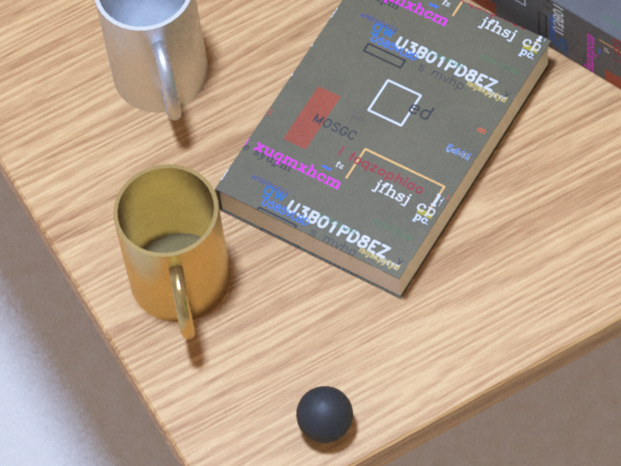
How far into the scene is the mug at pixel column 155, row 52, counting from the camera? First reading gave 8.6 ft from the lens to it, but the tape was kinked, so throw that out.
Approx. 7.4 ft
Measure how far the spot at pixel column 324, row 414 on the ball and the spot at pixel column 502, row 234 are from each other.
Approx. 0.7 ft
